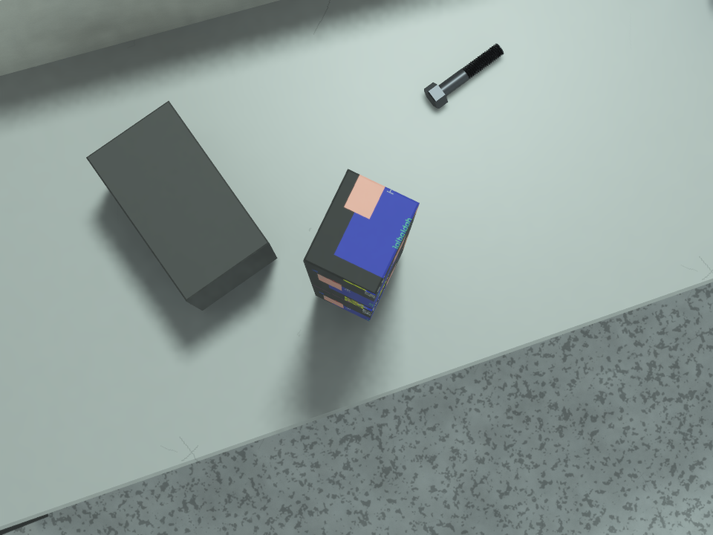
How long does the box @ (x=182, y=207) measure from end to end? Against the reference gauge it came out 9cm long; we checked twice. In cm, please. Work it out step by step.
Real size = 9.0 cm, as given
There's nothing to calculate: the length is 9.0 cm.
